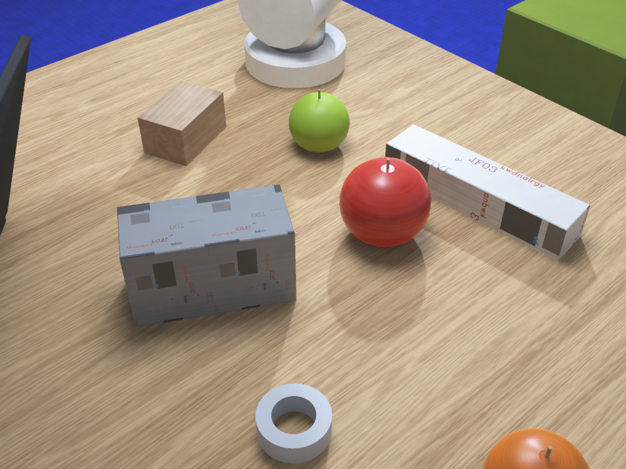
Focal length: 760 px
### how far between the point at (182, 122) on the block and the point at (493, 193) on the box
Roughly 313 mm

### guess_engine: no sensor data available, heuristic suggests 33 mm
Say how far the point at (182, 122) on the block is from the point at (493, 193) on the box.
Roughly 313 mm

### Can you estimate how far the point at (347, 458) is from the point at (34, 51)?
Roughly 2269 mm

